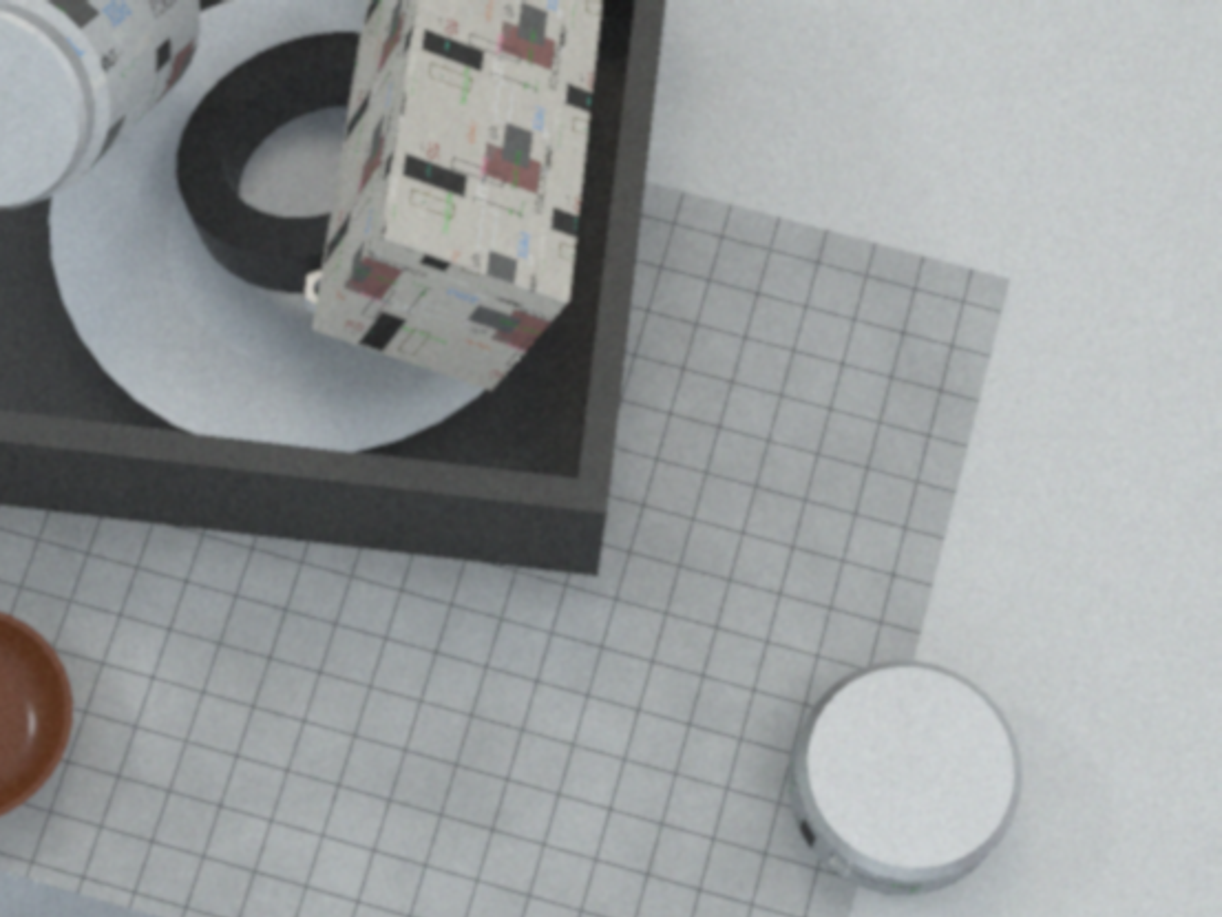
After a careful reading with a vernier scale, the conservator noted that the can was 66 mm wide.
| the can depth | 797 mm. |
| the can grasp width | 66 mm. |
